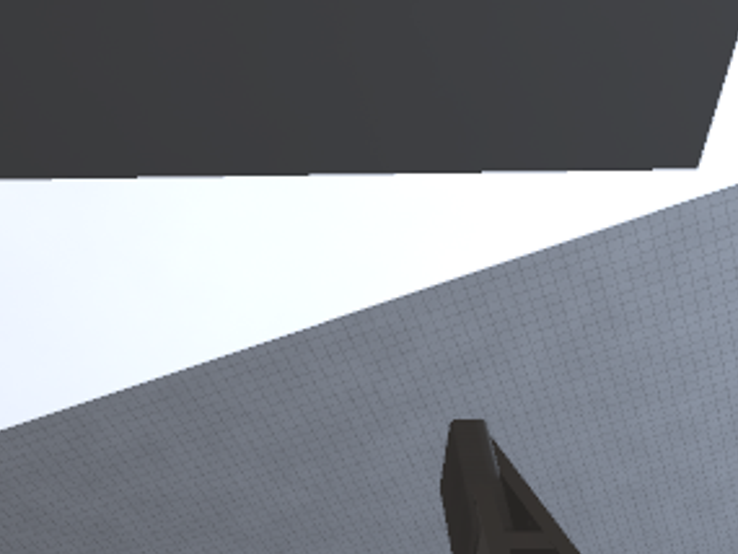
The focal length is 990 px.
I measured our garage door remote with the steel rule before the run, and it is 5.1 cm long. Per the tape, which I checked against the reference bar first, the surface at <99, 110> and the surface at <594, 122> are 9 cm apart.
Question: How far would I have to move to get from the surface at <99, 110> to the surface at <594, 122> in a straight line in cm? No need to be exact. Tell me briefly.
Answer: Straight line: 9 cm.

